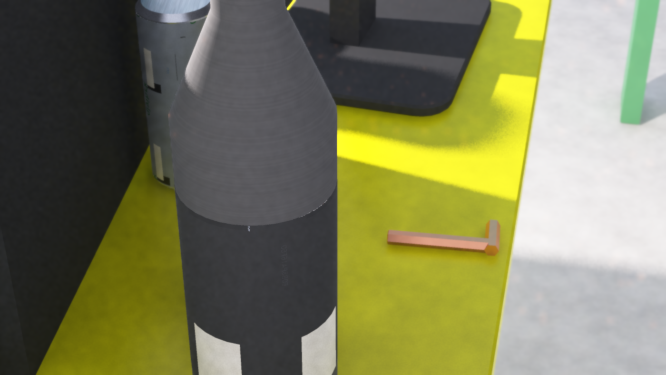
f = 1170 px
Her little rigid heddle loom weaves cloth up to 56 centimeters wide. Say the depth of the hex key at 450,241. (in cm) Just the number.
74.6

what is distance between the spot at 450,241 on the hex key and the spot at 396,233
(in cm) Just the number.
3.5

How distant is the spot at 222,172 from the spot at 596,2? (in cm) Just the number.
259.4

